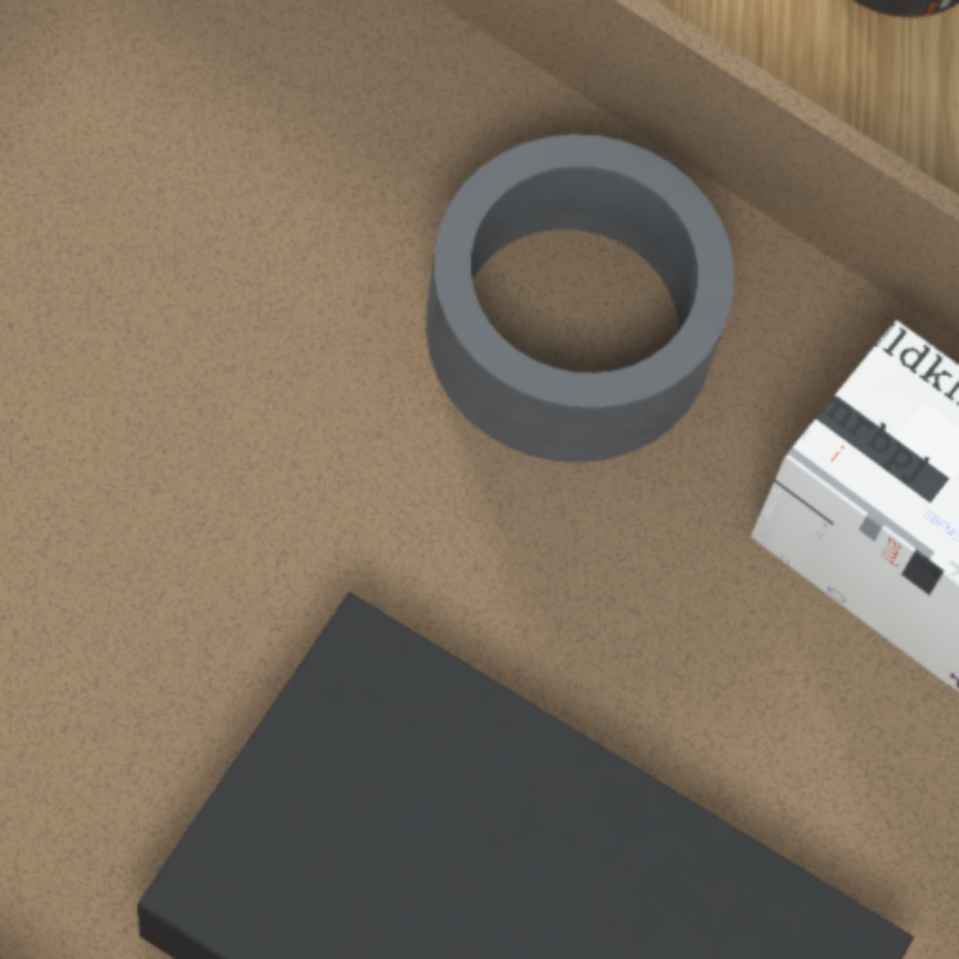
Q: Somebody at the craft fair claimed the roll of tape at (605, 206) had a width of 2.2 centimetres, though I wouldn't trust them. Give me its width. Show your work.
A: Distance ≈ 104.2 cm
Edges: (436, 251), (716, 344)
Size in the image = √((716 - 436)² + (344 - 251)²) = 295 px
Focal length ≈ 3160 px
True size = distance × size in the image / focal length = 104.2 × 295 / 3160 = 9.7 cm
